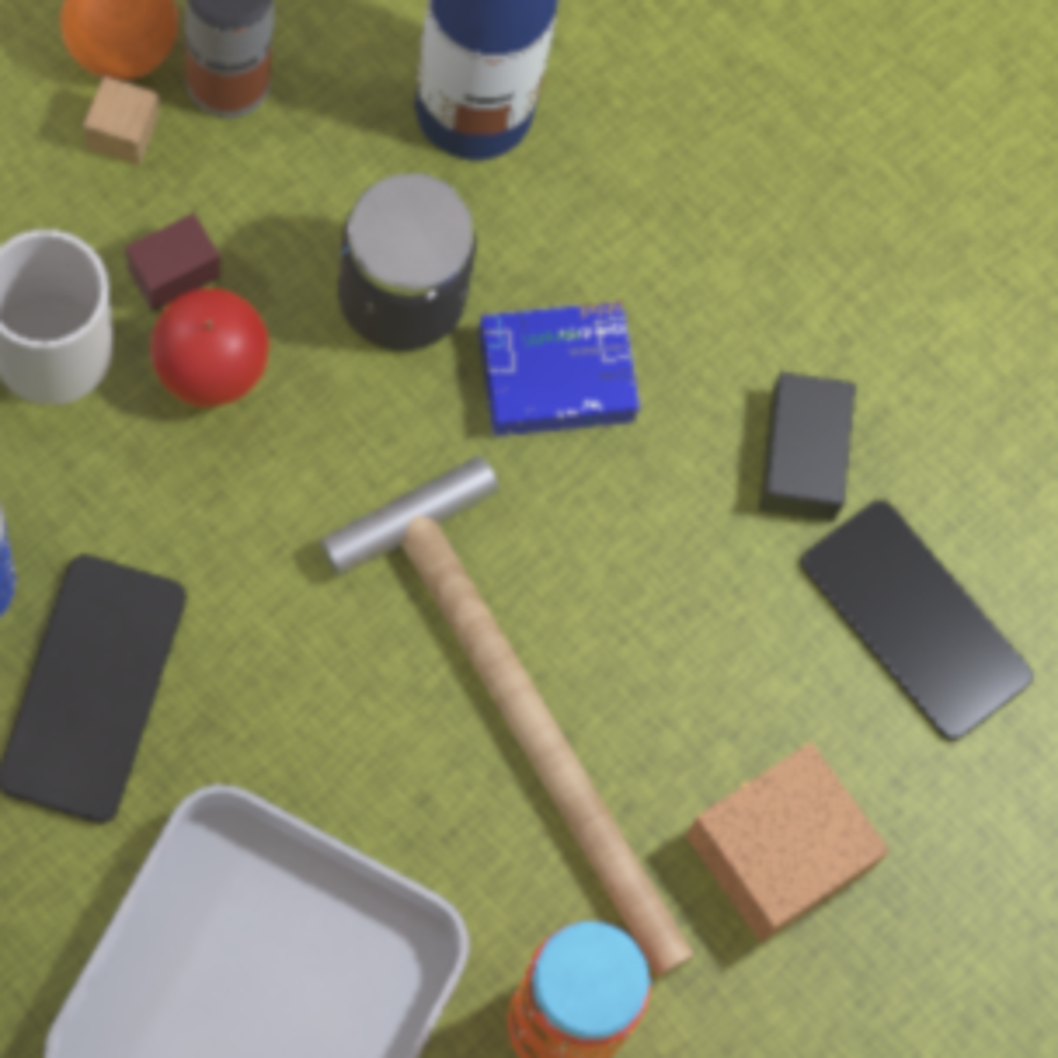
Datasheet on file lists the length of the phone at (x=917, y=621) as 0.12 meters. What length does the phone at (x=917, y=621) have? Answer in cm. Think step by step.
Real size ≈ 12.0 cm (your figure)
No estimate is needed, so the answer is 12.0 cm.
